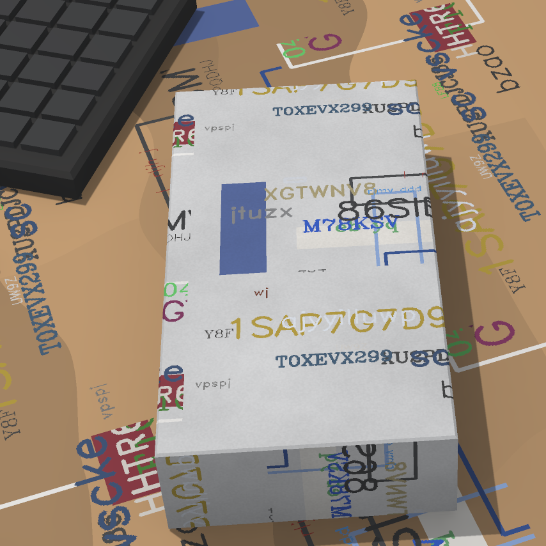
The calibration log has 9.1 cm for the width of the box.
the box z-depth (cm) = 52.2
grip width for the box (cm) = 9.1
